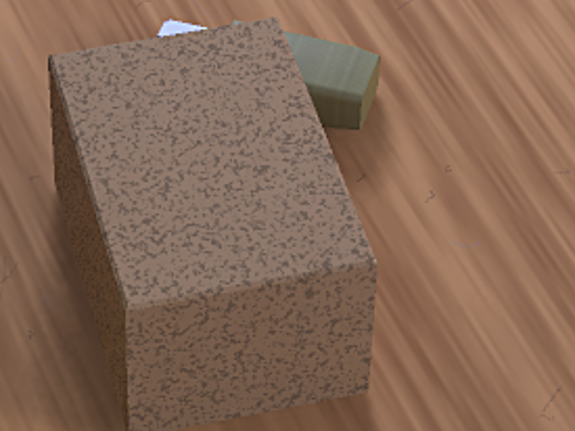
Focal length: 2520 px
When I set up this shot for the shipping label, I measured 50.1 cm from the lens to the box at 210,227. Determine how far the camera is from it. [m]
0.501 m
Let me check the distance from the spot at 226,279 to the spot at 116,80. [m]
0.061 m
